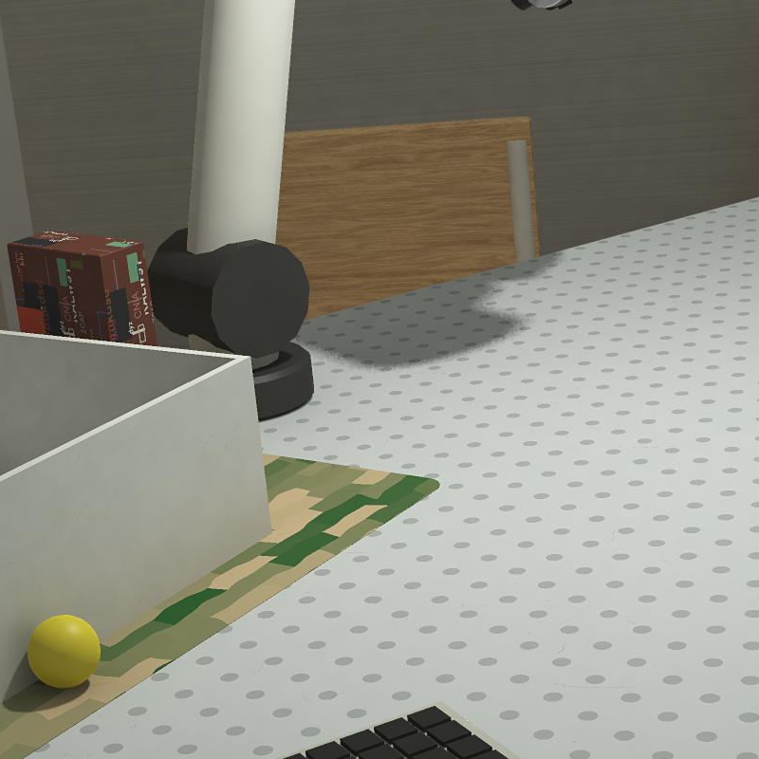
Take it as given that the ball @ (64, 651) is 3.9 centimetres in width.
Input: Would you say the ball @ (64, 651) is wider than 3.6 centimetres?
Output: yes
